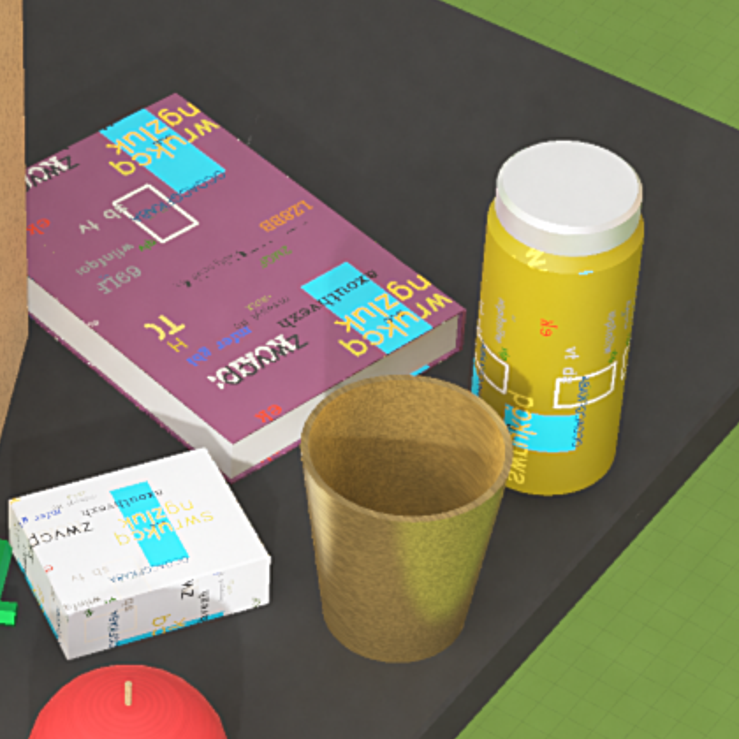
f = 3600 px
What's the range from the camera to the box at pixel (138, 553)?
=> About 1.41 m from the camera.
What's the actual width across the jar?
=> About 0.06 m across.
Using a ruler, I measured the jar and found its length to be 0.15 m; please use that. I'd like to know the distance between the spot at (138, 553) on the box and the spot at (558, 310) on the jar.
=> I get 0.19 m.
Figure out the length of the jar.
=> 0.15 m end to end.
